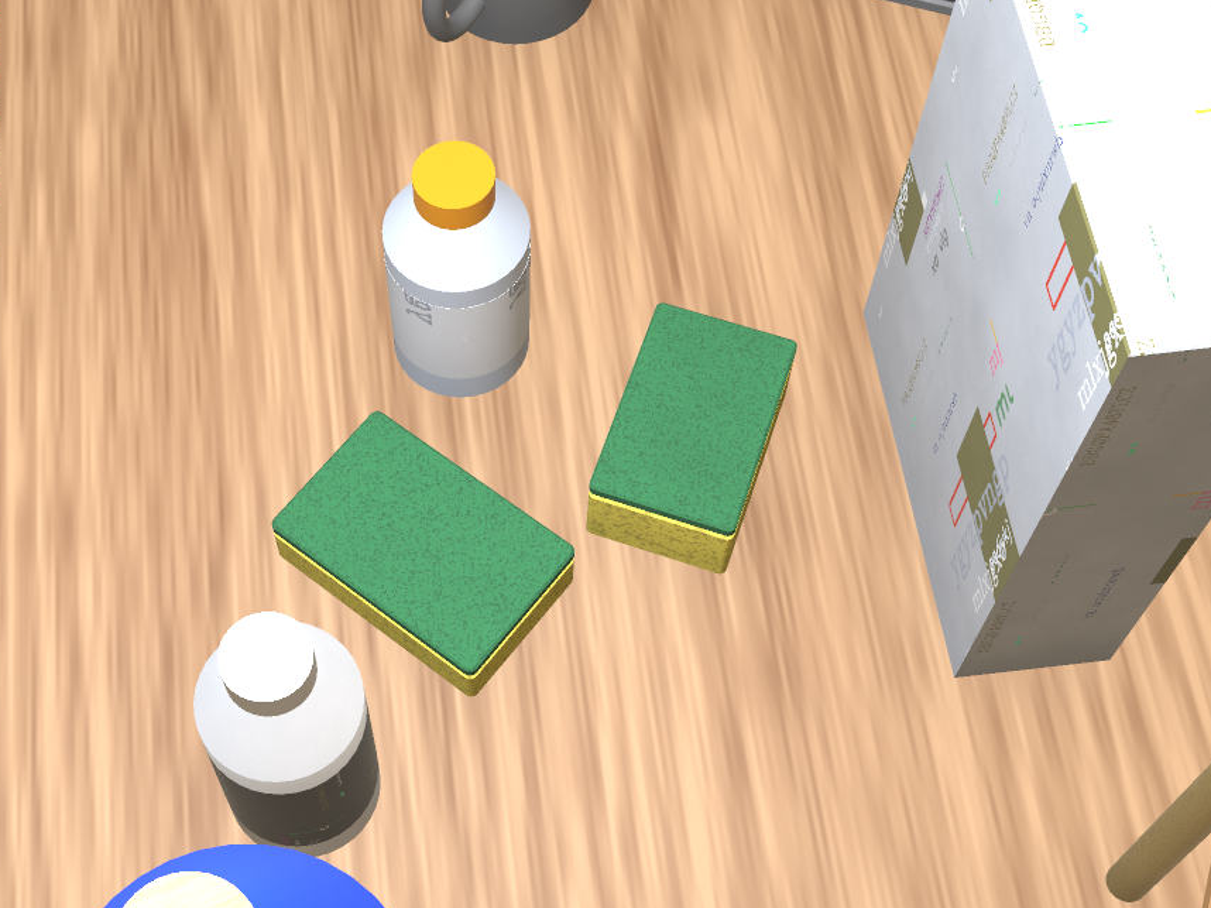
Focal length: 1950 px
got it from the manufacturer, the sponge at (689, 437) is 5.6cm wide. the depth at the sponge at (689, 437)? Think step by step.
Physical size ~ 5.6 cm, as given
Endpoints: (617, 411), (762, 460)
Size in the image = sqrt((762 - 617)**2 + (460 - 411)**2) = 153 px
Depth = focal length * physical size / size in the image = 1950 * 5.6 / 153 = 71.4 cm
